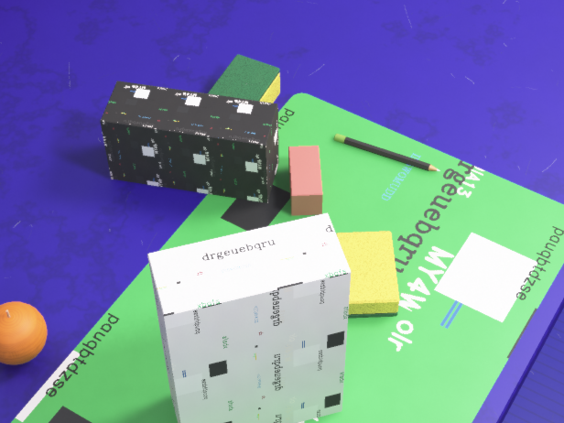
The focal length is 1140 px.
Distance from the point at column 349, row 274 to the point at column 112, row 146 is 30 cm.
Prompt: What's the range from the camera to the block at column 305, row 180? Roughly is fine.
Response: About 89 cm.

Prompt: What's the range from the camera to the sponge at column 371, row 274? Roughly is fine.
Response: About 84 cm.

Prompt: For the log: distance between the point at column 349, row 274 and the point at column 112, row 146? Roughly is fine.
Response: 30 cm.

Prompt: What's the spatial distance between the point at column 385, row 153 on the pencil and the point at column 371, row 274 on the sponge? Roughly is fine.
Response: About 14 cm.

